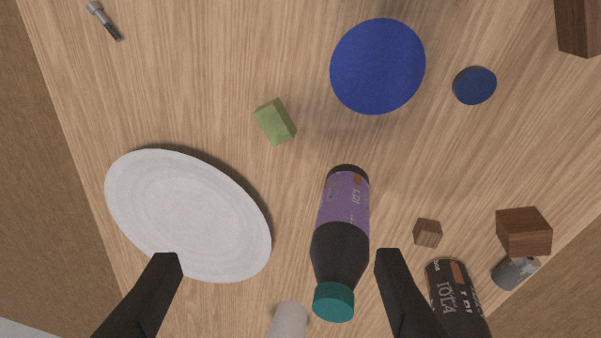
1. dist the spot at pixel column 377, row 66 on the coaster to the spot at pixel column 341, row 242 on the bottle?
~16 centimeters.
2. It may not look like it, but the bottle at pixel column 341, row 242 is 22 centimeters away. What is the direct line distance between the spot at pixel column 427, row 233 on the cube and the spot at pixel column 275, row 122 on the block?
~21.5 centimeters.
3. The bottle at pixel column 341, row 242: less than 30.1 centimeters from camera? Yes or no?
Yes.
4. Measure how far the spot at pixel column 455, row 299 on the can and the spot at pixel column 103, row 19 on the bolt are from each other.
~48.2 centimeters.
